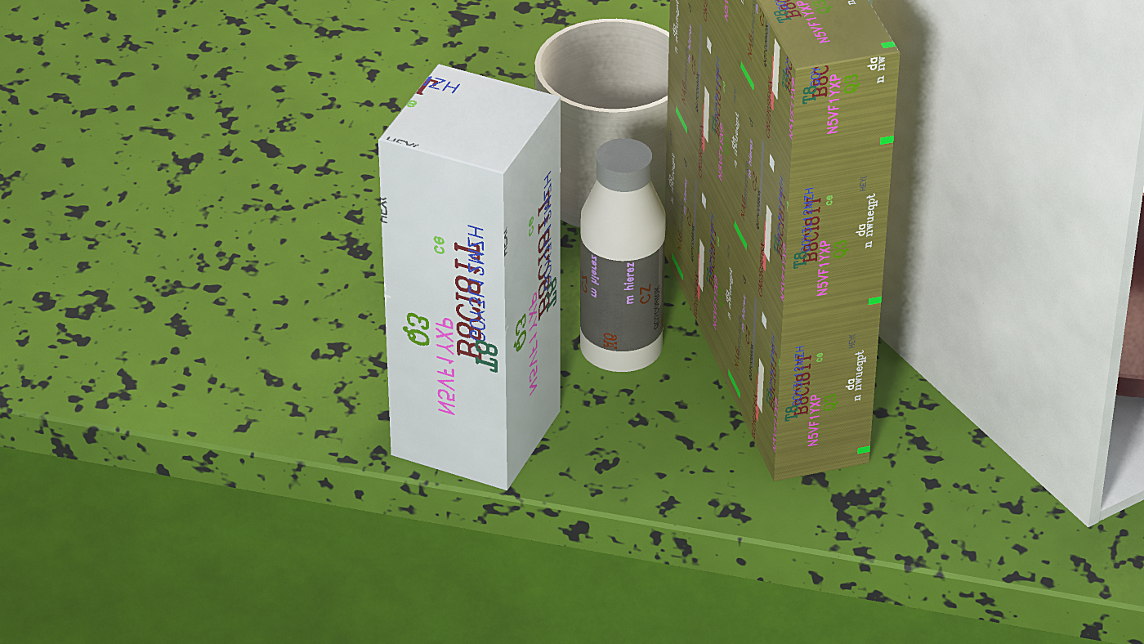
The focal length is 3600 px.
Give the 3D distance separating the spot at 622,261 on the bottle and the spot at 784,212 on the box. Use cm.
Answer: 15 cm
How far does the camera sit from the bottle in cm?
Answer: 194 cm
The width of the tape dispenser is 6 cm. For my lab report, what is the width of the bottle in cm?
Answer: 5 cm
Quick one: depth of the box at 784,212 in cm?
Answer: 181 cm
